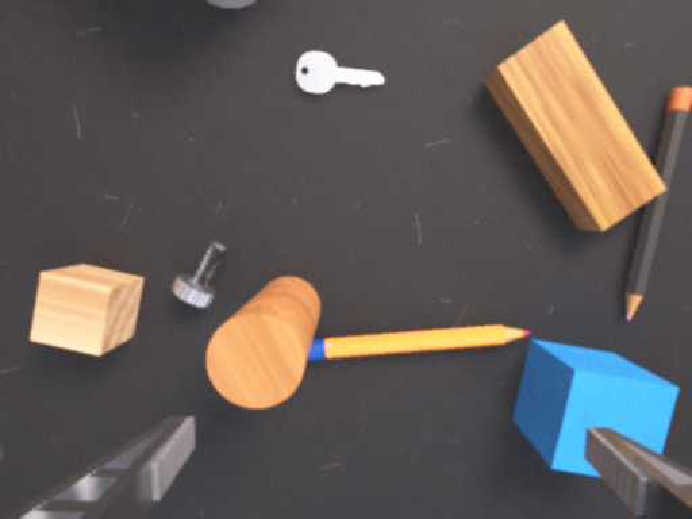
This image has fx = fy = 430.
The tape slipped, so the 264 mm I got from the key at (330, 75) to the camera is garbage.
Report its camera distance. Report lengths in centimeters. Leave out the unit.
20.3
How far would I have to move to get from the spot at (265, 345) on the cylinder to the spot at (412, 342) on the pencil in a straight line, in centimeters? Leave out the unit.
9.3
